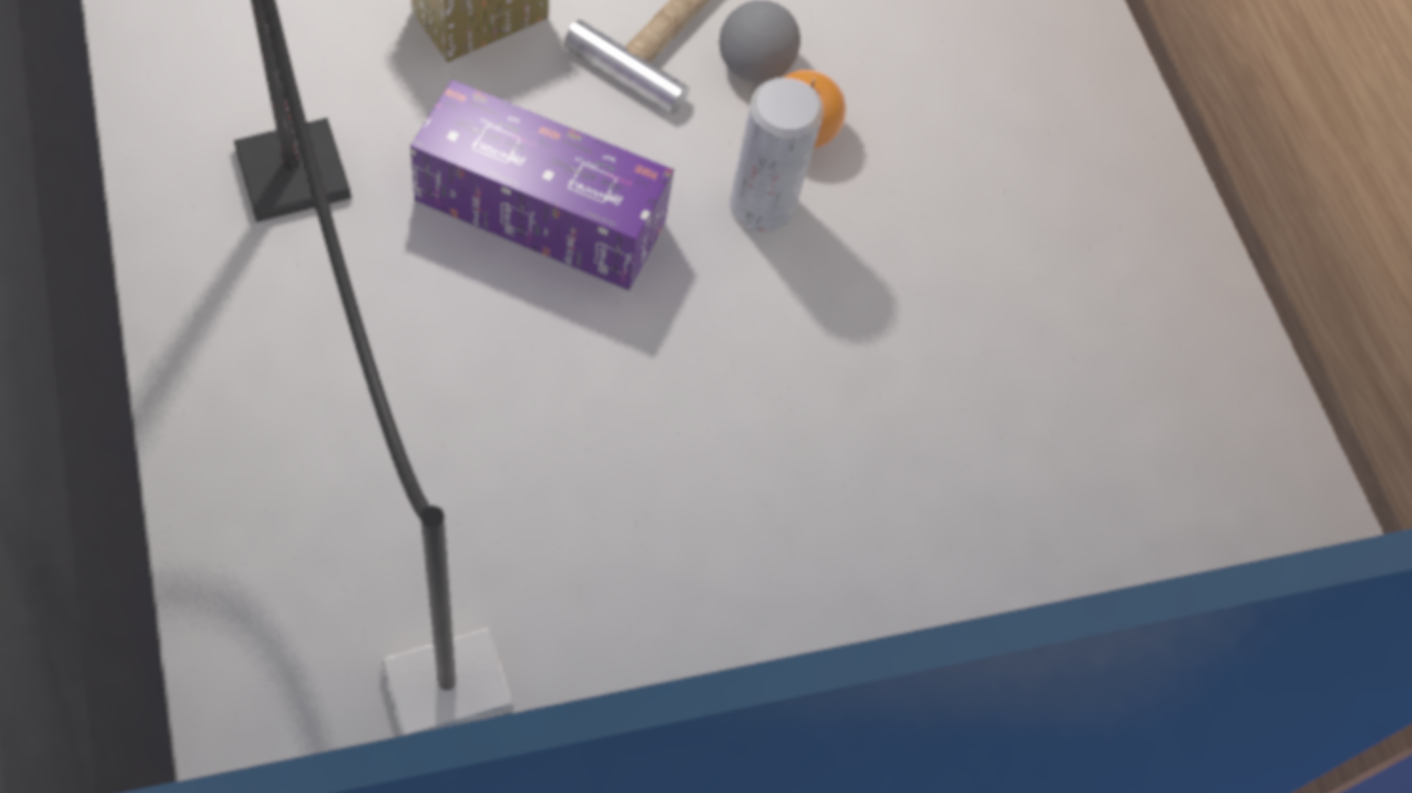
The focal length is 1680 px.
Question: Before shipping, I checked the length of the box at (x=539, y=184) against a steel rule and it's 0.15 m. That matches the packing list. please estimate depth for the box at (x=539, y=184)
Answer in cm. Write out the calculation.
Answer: Real size ≈ 15.0 cm (as stated)
Endpoints: (418, 132), (659, 233)
Size in pixels = √((659 − 418)² + (233 − 132)²) = 261 px
Distance from the camera = focal length × real size ÷ size in pixels = 1680 × 15.0 ÷ 261 = 96.6 cm
